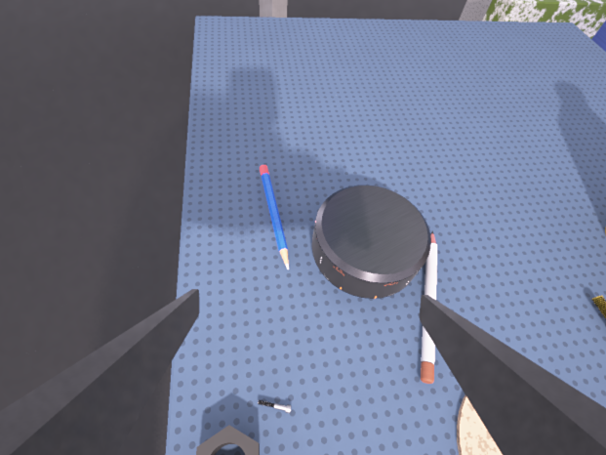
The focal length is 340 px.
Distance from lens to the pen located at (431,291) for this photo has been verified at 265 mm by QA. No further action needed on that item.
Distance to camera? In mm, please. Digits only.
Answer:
265
